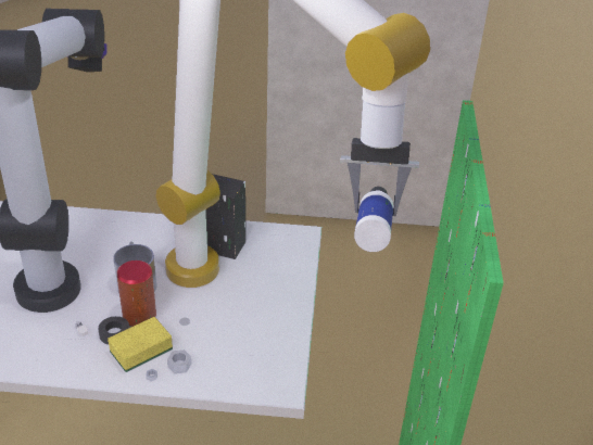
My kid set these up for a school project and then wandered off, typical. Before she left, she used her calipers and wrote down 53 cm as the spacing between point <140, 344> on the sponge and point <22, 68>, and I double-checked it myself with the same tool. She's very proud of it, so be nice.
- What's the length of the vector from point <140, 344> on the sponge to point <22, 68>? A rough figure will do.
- It comes to 53 cm.
